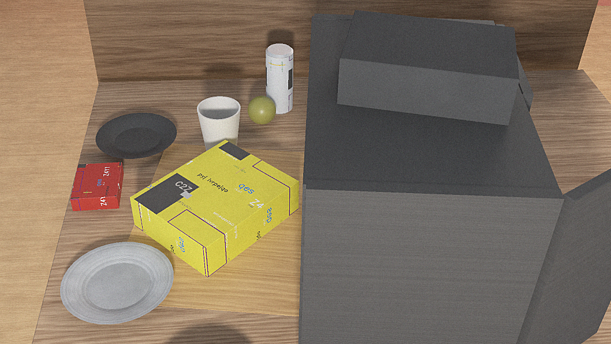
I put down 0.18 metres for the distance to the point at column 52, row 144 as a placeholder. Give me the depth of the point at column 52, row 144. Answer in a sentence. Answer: The range from the camera to the point at column 52, row 144 is 2.6 metres.
